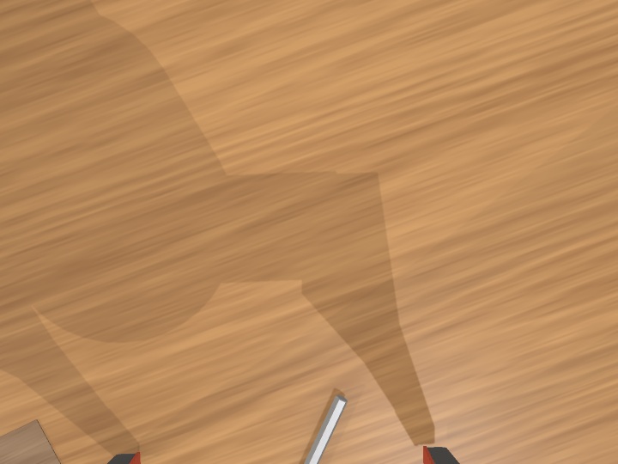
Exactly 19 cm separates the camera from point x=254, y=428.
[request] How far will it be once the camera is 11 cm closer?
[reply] 8 cm
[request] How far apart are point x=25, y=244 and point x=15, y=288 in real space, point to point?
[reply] Around 1.8 cm
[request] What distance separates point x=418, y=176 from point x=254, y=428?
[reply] Around 12.5 cm
